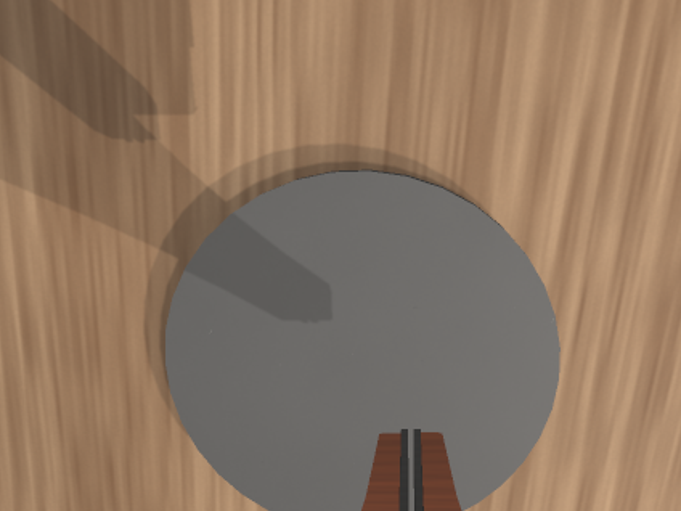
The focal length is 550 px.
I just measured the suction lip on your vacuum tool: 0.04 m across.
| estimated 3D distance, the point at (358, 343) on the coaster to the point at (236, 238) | 0.04 m |
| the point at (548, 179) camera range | 0.12 m |
